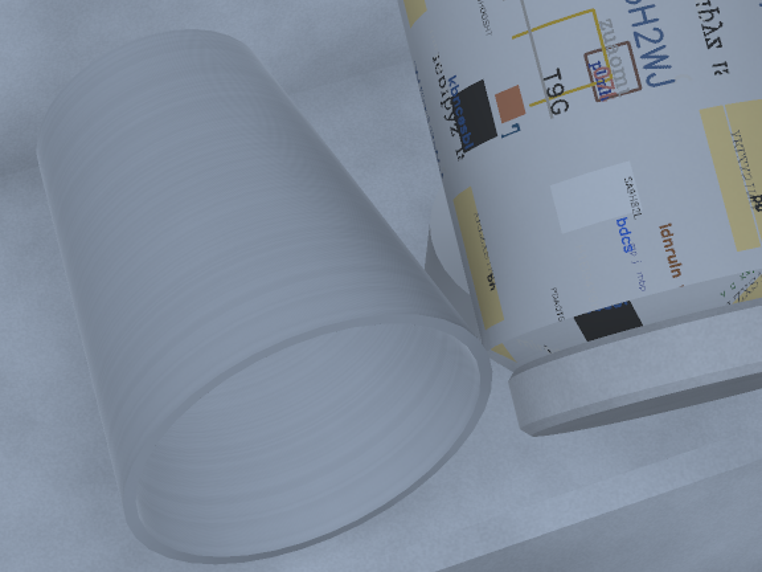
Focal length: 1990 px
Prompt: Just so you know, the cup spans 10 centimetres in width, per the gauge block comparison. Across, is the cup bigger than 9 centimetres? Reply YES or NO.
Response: YES.

